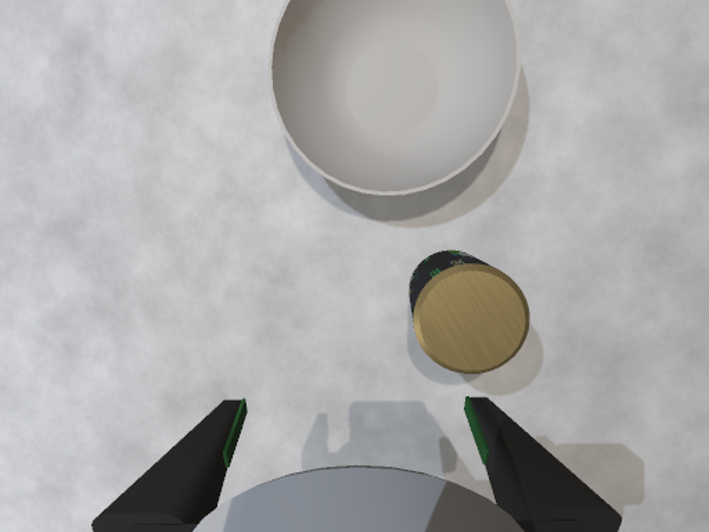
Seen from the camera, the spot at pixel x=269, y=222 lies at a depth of 36.5 centimetres.
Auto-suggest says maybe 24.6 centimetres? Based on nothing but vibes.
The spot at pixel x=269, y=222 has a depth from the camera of 36.5 centimetres.
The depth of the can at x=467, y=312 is 24.5 centimetres.
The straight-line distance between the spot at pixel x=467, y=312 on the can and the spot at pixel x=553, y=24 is 25.8 centimetres.
